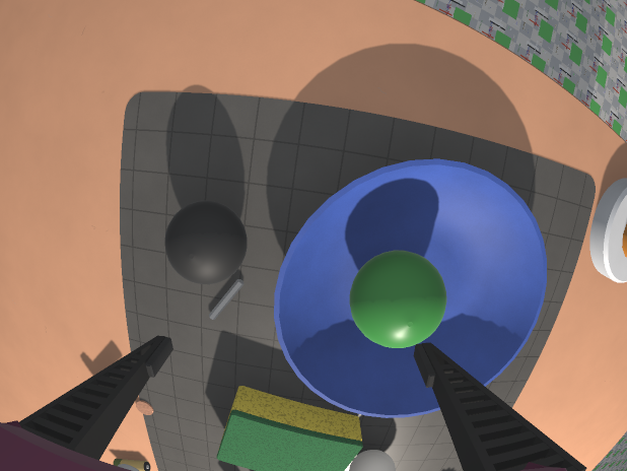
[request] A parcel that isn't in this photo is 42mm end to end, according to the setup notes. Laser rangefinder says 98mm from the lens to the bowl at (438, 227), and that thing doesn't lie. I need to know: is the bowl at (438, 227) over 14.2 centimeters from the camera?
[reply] No.
